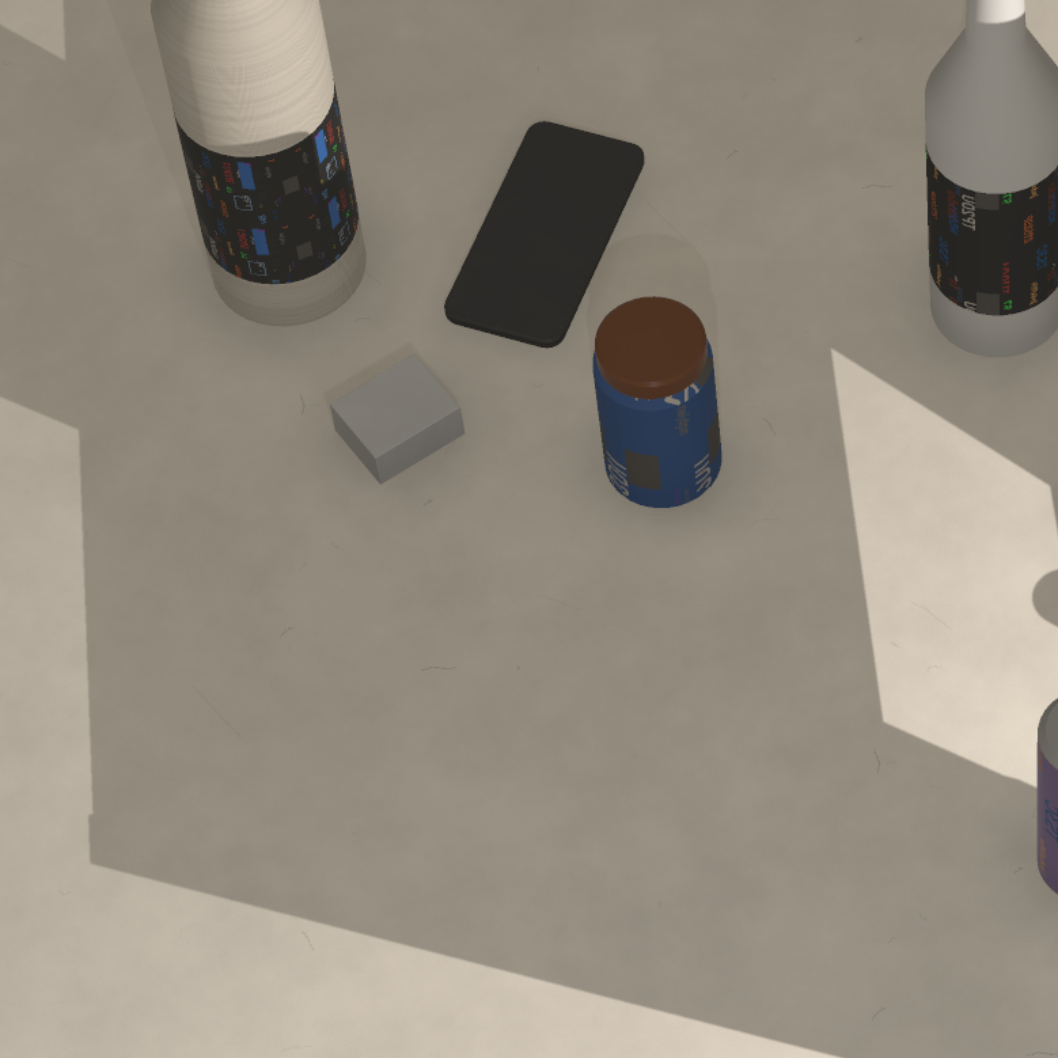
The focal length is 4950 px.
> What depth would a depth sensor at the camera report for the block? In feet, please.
~8.9 ft.
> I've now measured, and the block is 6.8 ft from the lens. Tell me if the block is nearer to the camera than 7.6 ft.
Yep.
